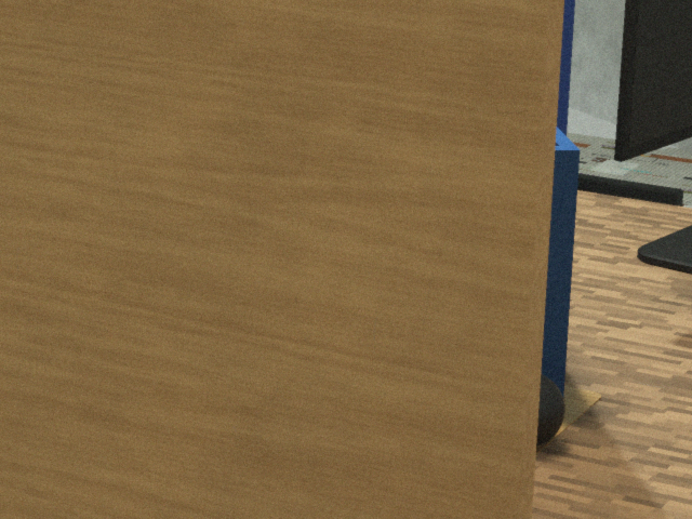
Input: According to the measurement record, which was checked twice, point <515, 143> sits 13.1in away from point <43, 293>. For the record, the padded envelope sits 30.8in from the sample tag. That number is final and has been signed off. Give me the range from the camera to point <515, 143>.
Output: 45.1in
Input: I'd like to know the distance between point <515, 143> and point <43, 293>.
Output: 13.1in
